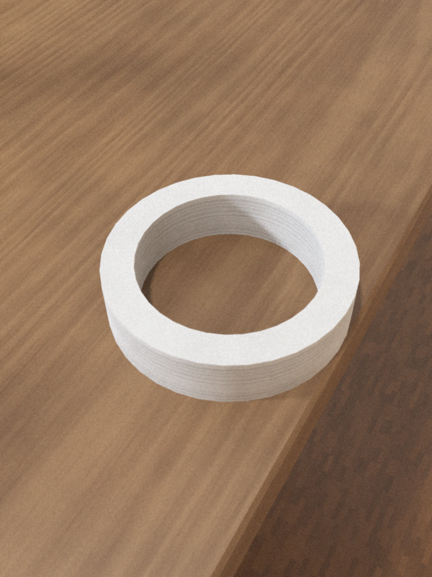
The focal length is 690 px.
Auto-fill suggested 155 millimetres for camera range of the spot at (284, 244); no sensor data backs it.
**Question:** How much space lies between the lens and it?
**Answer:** 307 millimetres from the camera.

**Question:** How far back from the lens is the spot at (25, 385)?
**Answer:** It's roughly 263 millimetres from the lens.

